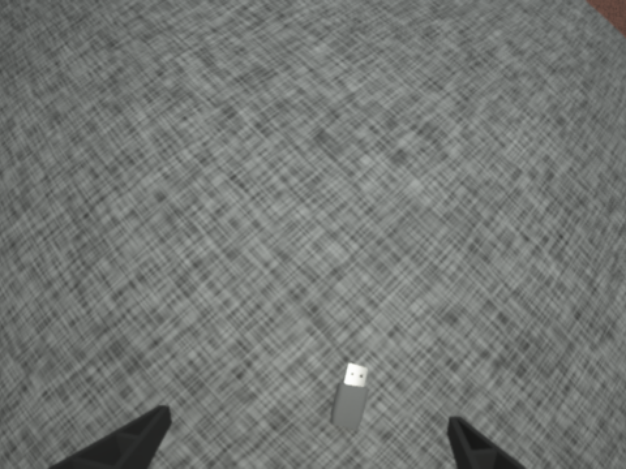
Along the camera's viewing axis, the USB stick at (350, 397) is 22.9 cm out.
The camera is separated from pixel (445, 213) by 28 cm.
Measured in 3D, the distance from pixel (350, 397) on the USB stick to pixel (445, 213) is 13.7 cm.
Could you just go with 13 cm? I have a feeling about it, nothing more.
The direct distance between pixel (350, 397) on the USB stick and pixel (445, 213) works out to 13.7 cm.
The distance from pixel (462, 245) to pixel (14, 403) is 31.7 cm.
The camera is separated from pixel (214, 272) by 25.6 cm.
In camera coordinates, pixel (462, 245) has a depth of 27.4 cm.
